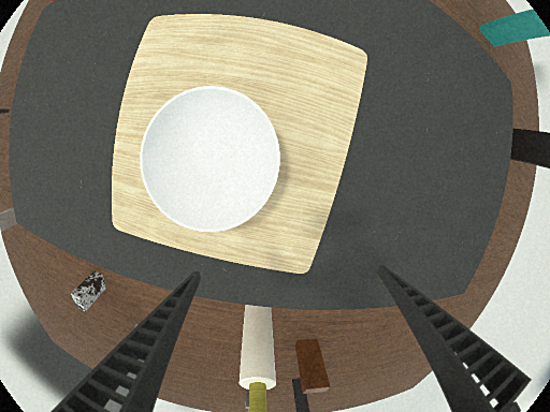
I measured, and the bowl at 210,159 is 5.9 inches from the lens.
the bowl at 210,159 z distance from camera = 5.9 inches
